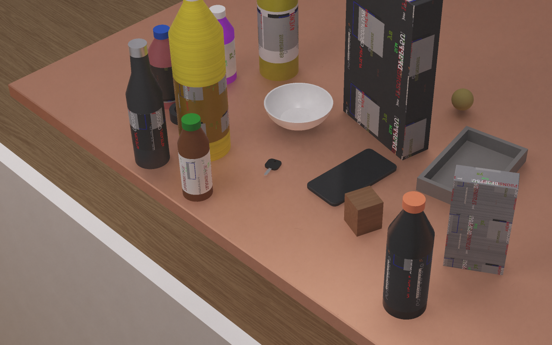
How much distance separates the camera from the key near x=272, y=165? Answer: 164 centimeters.
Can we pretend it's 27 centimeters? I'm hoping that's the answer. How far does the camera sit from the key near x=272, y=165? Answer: 164 centimeters.
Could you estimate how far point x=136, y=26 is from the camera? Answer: 201 centimeters.
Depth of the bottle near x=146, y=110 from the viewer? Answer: 156 centimeters.
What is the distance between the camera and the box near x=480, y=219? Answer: 137 centimeters.
